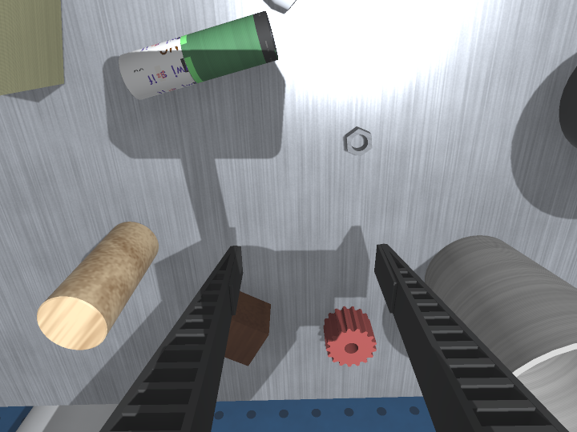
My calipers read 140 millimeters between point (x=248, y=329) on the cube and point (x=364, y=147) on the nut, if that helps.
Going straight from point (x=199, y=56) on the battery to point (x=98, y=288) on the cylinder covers 128 millimeters.
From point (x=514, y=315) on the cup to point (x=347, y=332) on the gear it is 113 millimeters.
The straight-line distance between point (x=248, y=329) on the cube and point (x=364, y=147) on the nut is 140 millimeters.
